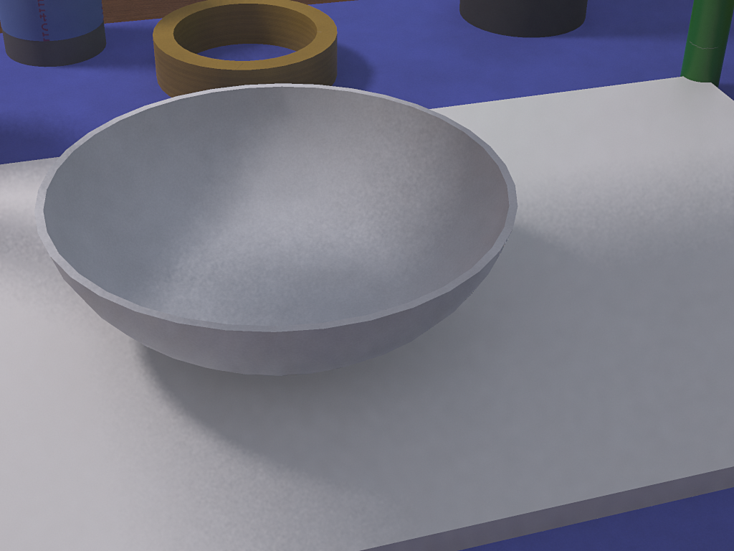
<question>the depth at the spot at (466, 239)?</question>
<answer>Roughly 17.6 inches.</answer>
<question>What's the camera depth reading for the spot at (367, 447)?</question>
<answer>Roughly 15.3 inches.</answer>
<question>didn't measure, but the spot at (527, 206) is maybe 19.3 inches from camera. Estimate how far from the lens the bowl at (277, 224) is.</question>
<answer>Roughly 19.3 inches.</answer>
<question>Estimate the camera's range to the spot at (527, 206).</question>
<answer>Roughly 20.3 inches.</answer>
